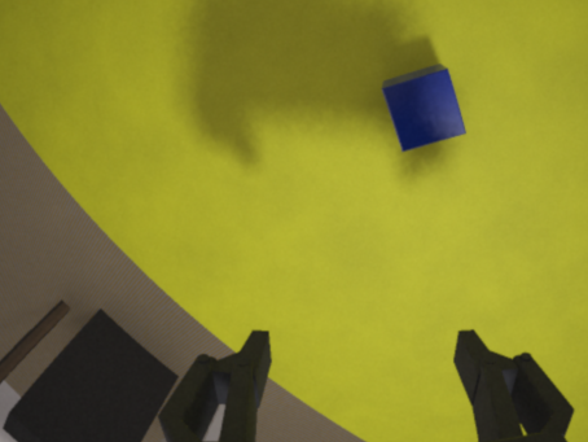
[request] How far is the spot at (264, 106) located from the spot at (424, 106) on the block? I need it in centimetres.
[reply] ~10.3 centimeters
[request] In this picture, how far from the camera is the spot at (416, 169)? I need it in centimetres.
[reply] ~23.6 centimeters
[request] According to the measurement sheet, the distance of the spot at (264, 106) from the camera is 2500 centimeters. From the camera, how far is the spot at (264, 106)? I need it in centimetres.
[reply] I think there's been a mix-up: it looks like 24.1 centimeters, not 2500 centimeters.
